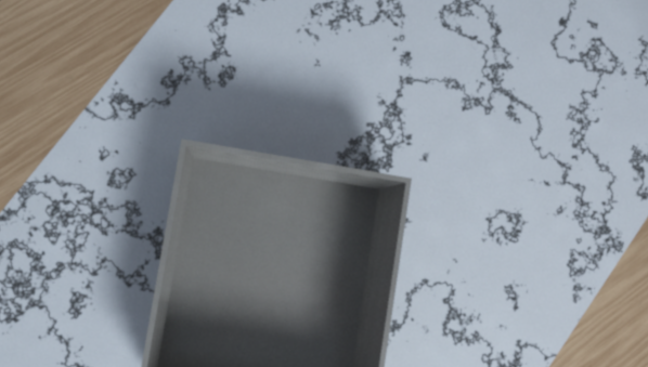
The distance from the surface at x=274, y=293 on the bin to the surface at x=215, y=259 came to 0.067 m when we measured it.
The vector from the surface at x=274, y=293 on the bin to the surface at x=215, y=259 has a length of 0.067 m.
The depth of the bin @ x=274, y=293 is 0.619 m.
